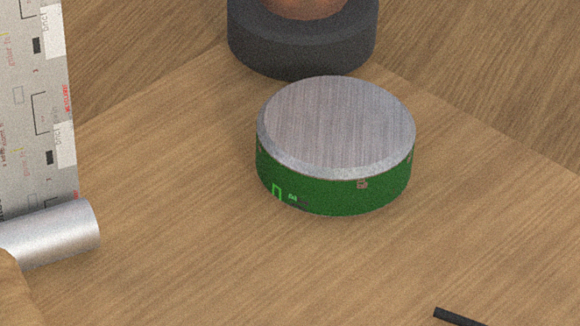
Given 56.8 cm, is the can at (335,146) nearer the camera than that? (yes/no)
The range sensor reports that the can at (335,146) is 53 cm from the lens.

yes

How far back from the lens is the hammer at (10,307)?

Depth: 46.6 cm.

